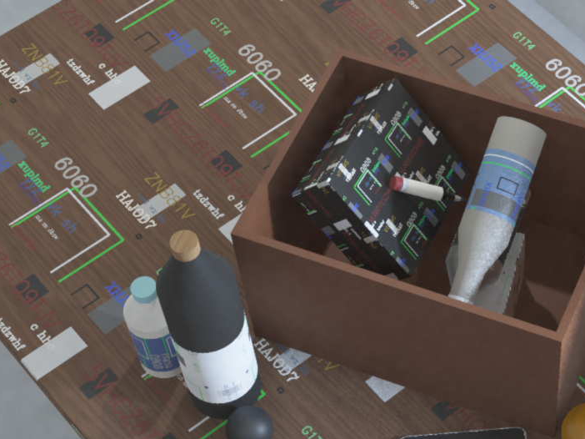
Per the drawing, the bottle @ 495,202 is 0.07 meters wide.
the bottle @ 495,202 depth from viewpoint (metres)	2.1
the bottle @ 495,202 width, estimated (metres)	0.07
